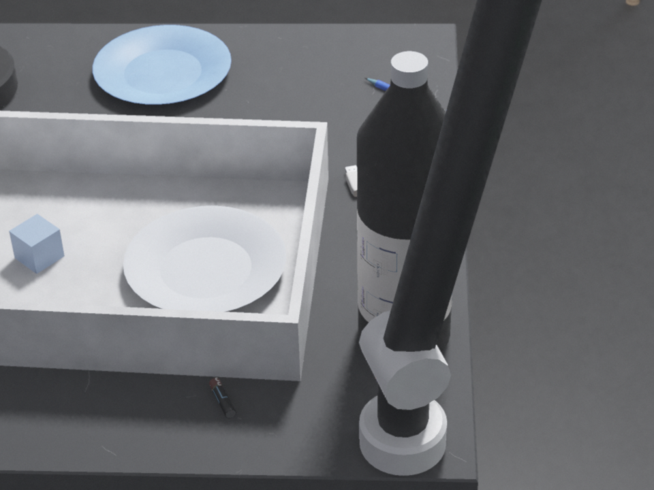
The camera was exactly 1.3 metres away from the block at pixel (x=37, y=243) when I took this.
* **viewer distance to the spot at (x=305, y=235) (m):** 1.3
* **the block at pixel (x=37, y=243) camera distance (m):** 1.3
